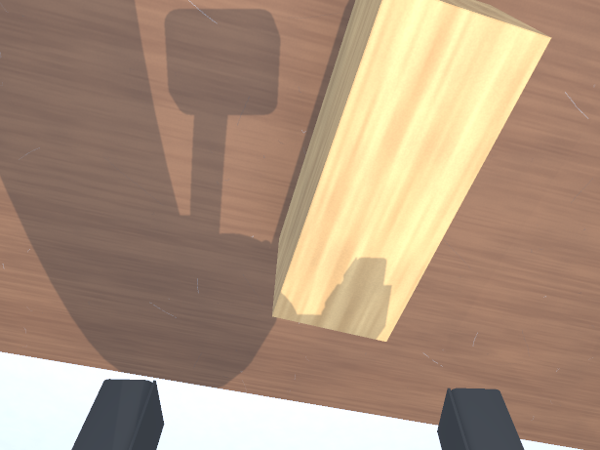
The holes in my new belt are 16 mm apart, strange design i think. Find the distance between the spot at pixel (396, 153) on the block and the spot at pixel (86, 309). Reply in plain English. About 237 mm.
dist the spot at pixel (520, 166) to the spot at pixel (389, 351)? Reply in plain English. roughly 152 mm
